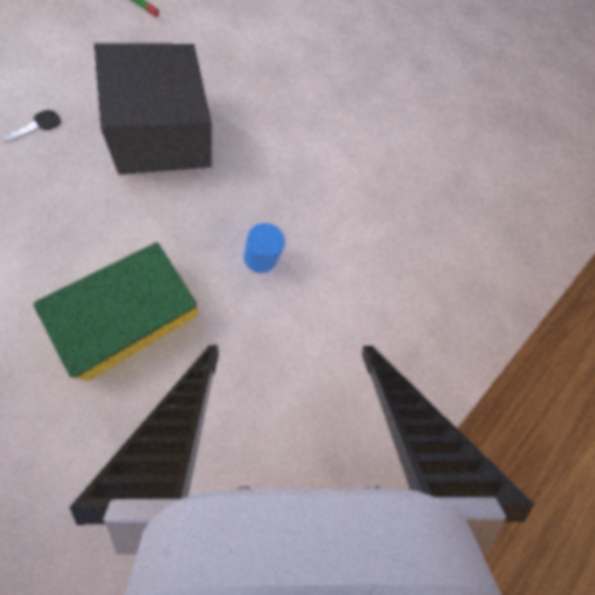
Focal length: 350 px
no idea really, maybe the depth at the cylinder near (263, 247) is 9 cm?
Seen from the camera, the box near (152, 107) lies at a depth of 26 cm.
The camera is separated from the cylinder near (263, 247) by 28 cm.
